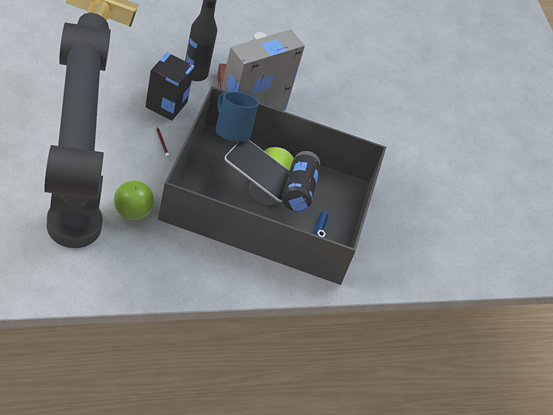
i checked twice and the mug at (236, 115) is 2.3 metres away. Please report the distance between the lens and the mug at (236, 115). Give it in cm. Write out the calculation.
Distance = 230.0 cm (from the question)
No estimate is needed, so the answer is 230.0 cm.
